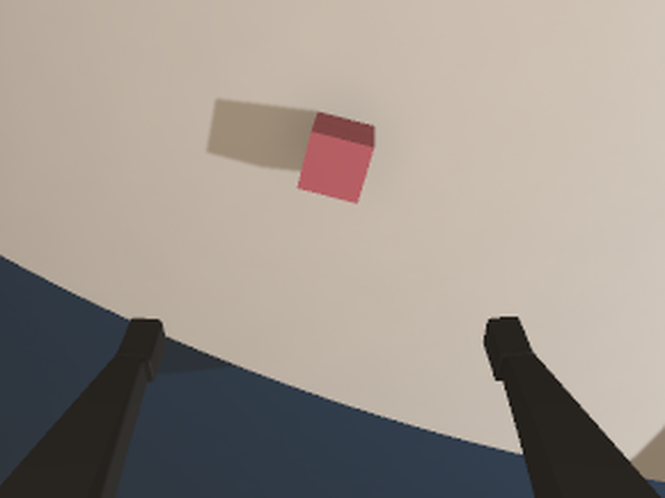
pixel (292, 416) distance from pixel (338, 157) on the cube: 1228 mm
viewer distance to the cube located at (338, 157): 405 mm
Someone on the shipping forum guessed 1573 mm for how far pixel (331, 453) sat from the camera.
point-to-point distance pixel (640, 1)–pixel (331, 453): 1457 mm
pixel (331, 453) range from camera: 1585 mm
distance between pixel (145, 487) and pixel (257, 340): 1538 mm
